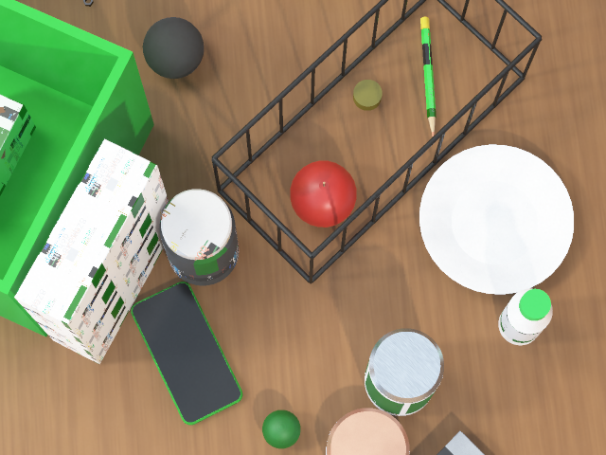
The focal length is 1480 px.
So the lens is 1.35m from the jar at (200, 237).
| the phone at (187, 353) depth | 1.43m |
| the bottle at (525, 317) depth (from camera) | 1.35m |
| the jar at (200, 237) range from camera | 1.35m |
